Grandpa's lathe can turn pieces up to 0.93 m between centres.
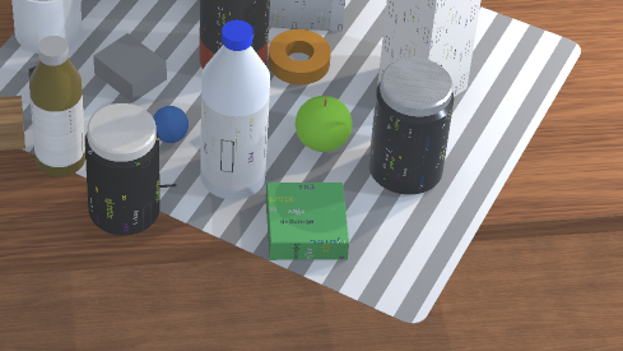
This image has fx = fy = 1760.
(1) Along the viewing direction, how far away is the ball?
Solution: about 1.86 m
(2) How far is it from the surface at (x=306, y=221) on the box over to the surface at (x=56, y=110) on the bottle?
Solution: about 0.28 m
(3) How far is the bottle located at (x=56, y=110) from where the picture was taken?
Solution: about 1.79 m
